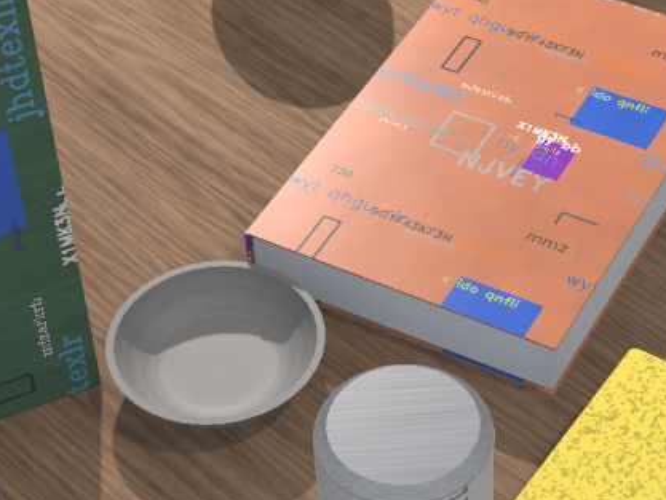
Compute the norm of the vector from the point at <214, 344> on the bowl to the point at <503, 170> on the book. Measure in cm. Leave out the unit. 13.5
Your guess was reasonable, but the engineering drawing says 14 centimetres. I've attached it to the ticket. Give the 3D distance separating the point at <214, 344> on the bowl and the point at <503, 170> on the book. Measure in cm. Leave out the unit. 14
